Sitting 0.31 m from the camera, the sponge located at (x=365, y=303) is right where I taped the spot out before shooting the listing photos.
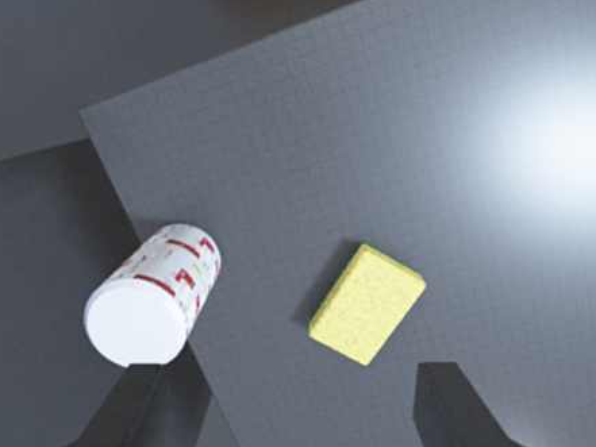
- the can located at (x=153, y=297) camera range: 0.226 m.
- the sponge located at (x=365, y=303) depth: 0.31 m.
